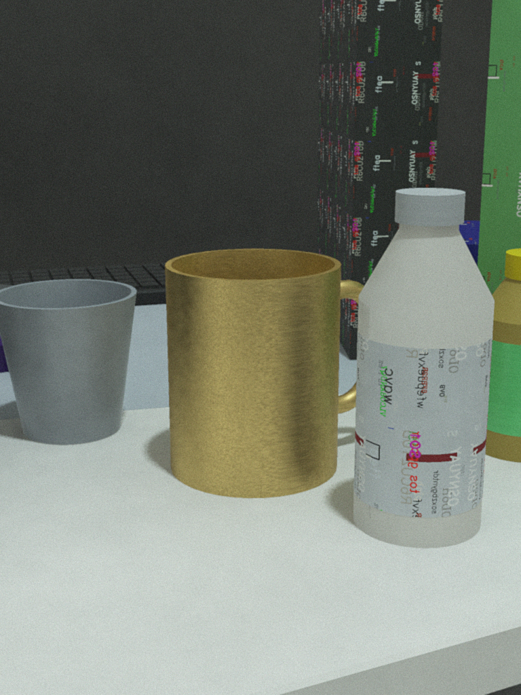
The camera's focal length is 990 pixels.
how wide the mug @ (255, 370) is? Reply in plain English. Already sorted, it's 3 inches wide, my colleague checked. 3 inches wide.
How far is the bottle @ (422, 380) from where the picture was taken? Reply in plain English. Depth: 14 inches.
